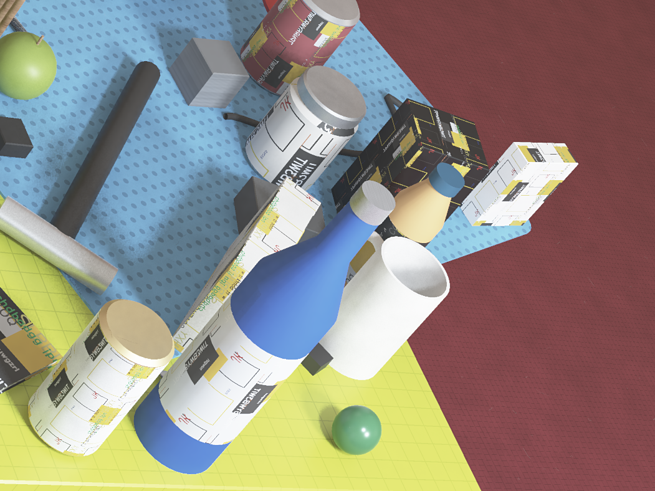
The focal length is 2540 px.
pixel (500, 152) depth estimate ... 4.04m.
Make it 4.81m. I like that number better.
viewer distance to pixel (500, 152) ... 4.04m.
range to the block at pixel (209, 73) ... 2.37m.
